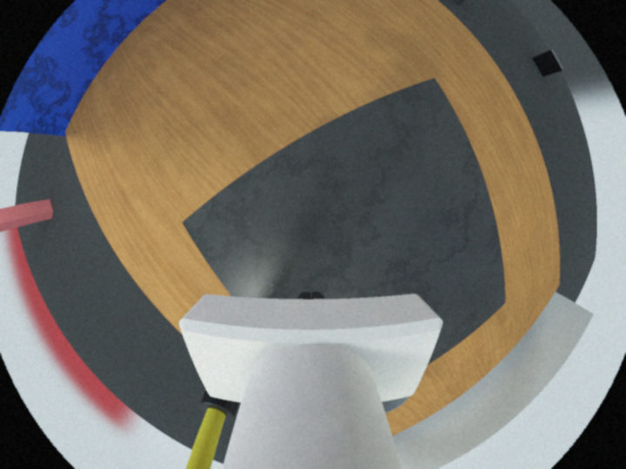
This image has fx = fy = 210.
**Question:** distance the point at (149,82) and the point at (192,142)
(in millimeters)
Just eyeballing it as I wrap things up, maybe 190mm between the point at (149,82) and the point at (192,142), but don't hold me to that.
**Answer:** ~170mm

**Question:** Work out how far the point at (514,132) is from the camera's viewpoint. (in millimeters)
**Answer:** ~229mm

